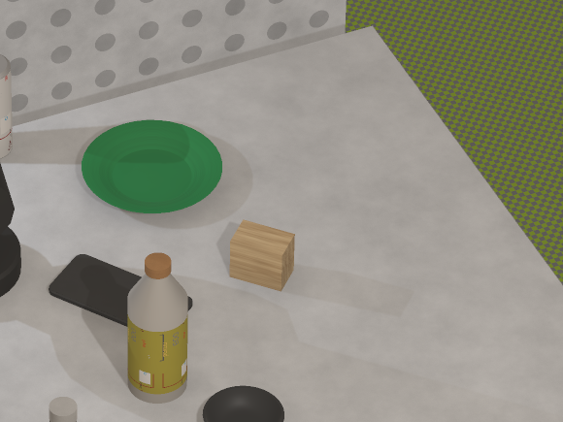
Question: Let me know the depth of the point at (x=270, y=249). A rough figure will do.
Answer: Approximately 5.3 m

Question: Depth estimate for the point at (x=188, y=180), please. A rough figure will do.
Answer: Approximately 5.5 m

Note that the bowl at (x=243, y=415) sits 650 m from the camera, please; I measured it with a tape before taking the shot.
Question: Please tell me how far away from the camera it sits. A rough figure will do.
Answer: That 650 m doesn't fit this picture. I'd estimate 5.2 m.

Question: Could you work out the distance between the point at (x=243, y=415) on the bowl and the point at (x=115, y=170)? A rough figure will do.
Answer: Approximately 0.4 m

